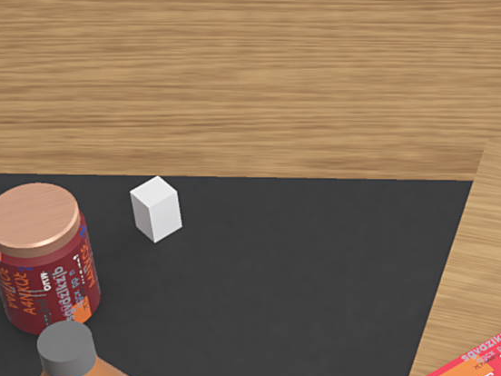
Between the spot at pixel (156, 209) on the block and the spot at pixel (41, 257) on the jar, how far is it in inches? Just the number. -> 5.8
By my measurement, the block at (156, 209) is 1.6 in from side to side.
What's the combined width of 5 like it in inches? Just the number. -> 8
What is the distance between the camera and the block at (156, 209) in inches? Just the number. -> 49.9
